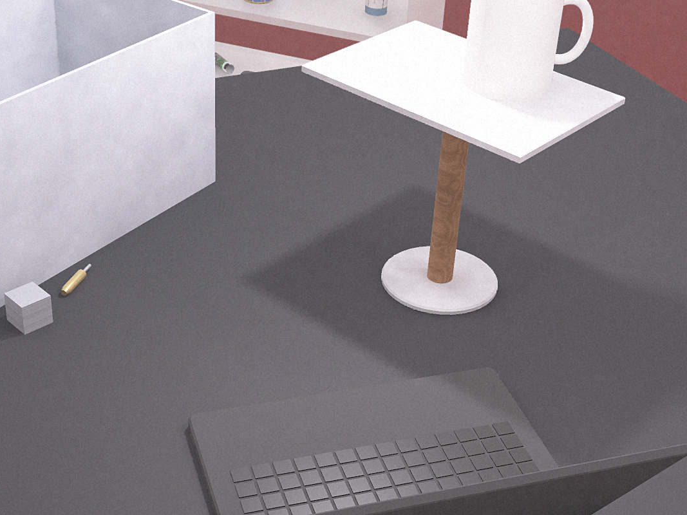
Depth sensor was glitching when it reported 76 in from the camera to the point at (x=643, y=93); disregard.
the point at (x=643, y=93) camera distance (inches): 70
